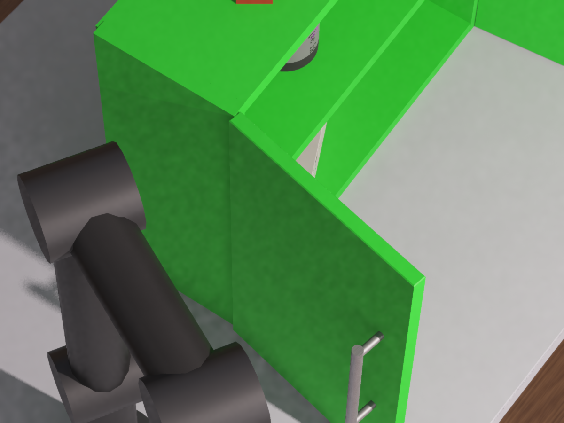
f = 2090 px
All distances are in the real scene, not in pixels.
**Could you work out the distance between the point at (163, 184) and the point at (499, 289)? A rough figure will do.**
about 40 cm

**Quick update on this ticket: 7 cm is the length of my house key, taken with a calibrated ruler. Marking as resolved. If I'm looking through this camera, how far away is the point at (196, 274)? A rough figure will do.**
about 212 cm

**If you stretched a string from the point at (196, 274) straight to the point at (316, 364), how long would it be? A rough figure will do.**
about 17 cm

